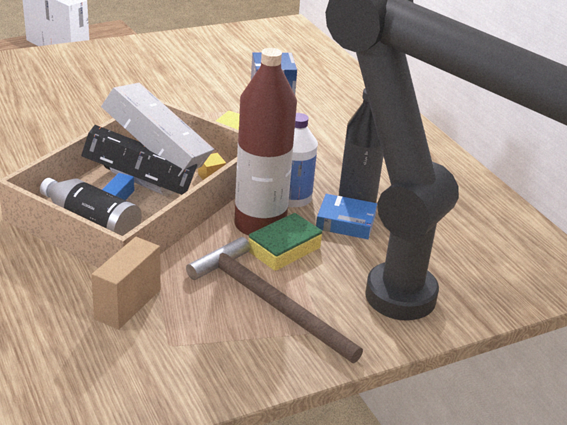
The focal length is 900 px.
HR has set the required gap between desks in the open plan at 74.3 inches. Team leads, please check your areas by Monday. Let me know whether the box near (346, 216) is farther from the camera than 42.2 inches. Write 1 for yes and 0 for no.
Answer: 1
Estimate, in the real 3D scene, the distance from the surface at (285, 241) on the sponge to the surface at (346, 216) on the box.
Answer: approximately 5.4 inches
